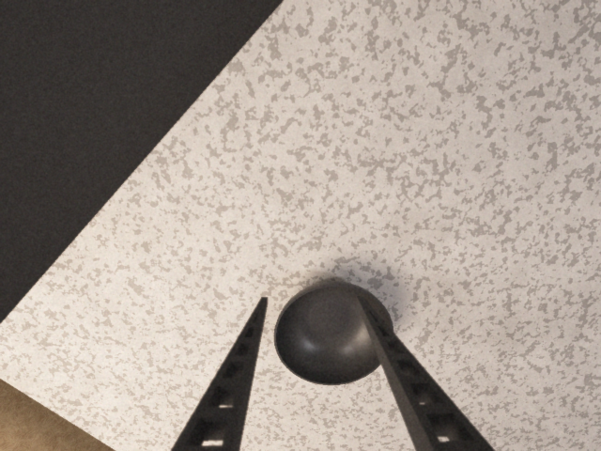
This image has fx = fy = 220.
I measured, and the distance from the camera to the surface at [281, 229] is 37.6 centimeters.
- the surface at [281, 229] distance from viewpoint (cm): 37.6
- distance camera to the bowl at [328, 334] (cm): 42.3
